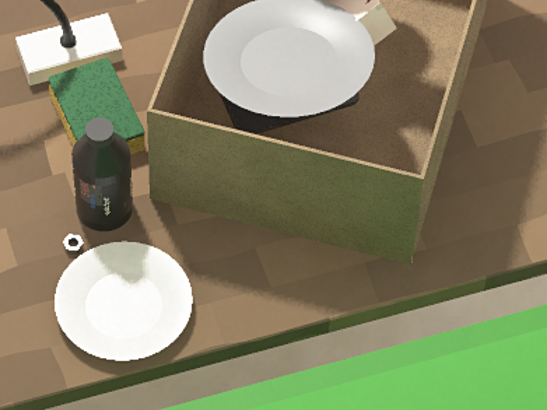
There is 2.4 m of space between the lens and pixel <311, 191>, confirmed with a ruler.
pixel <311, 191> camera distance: 2.4 m
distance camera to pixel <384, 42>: 2.63 m
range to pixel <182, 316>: 2.41 m
